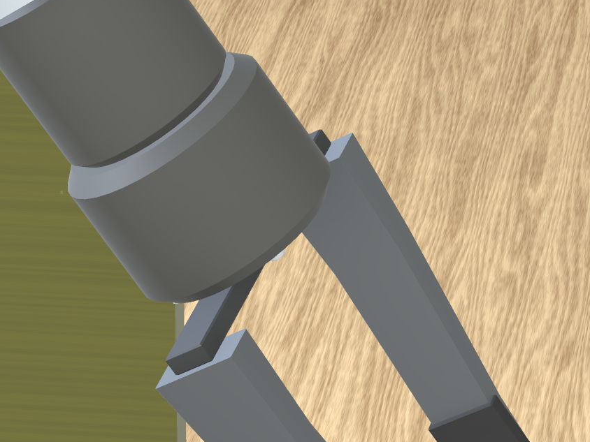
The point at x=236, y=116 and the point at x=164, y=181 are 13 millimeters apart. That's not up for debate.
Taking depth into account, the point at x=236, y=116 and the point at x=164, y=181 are 13 millimeters apart.
